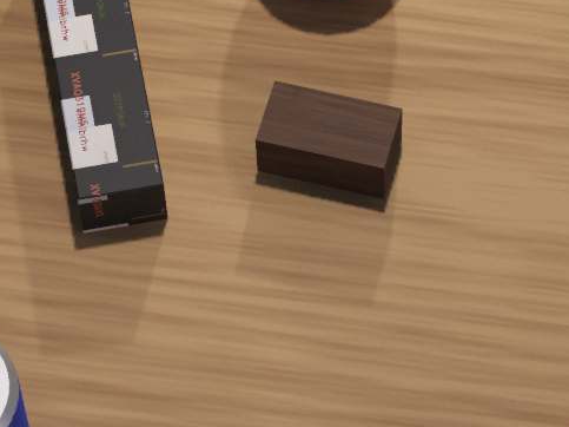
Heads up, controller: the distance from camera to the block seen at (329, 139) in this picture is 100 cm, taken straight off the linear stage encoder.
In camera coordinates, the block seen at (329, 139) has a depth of 100 cm.
